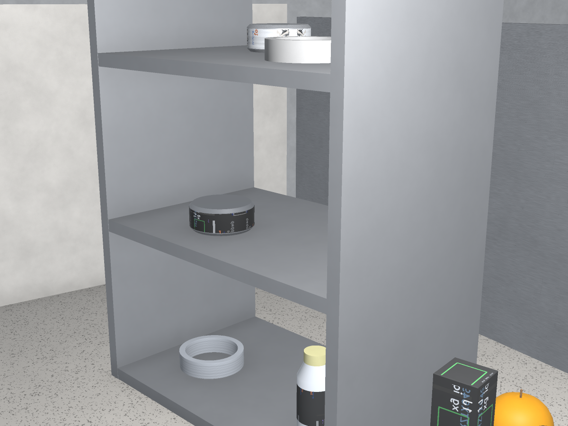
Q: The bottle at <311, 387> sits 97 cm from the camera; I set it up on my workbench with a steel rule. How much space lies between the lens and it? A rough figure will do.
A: That's 97 cm.
